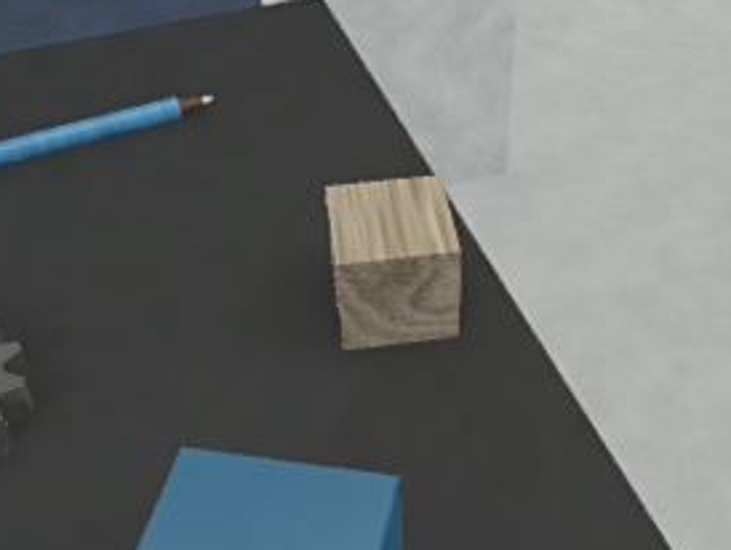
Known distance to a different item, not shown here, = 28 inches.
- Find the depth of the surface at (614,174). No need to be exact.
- 71 inches
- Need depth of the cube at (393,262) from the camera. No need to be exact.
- 12 inches
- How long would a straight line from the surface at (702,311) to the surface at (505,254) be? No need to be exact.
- 12 inches
